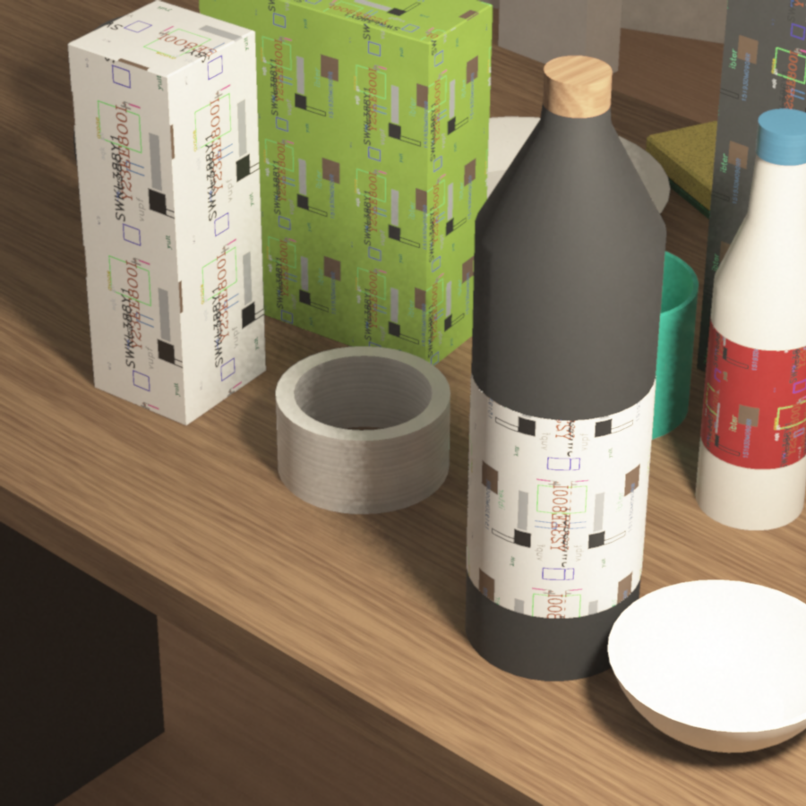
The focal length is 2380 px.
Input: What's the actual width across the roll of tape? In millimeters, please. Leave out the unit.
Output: 93
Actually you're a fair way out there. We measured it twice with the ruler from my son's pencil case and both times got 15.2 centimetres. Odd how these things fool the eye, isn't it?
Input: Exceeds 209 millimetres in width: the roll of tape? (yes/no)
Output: No
